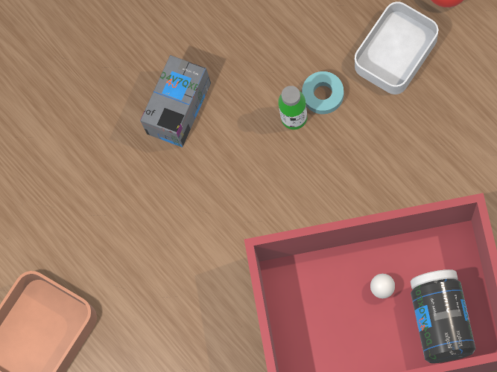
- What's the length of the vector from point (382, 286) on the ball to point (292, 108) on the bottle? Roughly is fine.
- approximately 32 cm
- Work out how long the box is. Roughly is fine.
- approximately 14 cm
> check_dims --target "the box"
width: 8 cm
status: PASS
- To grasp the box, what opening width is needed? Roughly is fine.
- 8 cm
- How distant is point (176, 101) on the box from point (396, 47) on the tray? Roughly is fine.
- approximately 38 cm
